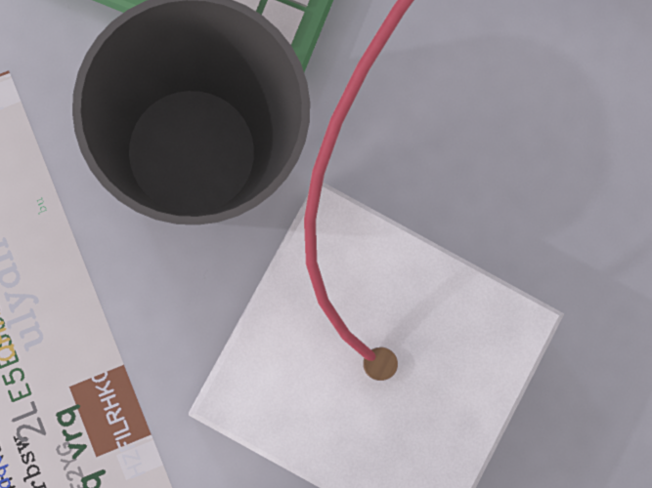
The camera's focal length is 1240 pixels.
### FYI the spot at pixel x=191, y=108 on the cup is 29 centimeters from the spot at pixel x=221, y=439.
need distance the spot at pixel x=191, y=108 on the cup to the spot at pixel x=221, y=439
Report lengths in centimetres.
29 centimeters

